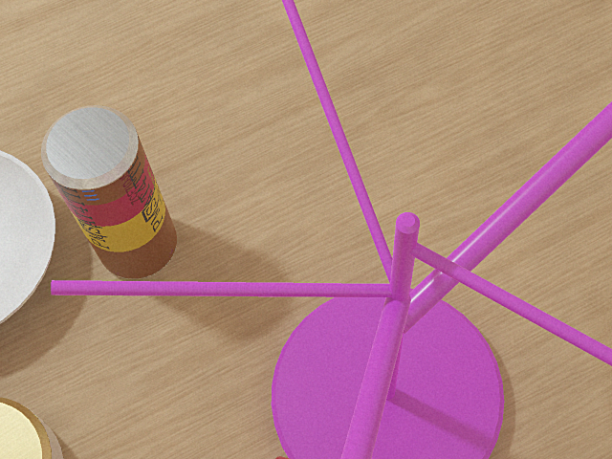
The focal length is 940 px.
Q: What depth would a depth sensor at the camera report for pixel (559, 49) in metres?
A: 0.687 m.
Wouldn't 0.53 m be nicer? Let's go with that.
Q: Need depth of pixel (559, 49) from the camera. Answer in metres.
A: 0.687 m.
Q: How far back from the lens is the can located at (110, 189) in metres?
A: 0.512 m.
